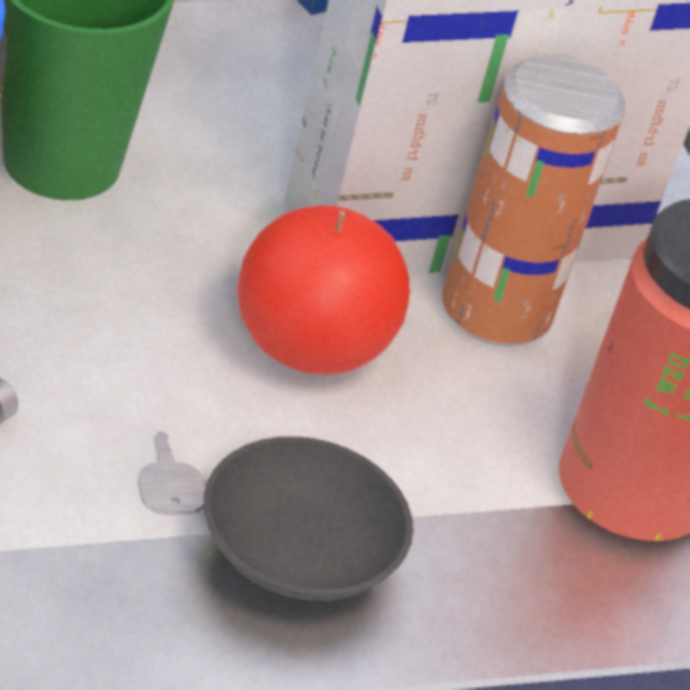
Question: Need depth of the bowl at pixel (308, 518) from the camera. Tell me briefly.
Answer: The bowl at pixel (308, 518) is at a depth of 40.2in.

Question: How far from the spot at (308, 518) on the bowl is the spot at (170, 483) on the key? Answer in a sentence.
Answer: The vector from the spot at (170, 483) on the key to the spot at (308, 518) on the bowl has a length of 2.4in.

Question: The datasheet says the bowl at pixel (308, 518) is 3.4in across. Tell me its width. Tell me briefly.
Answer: The bowl at pixel (308, 518) has a width of 3.4in.

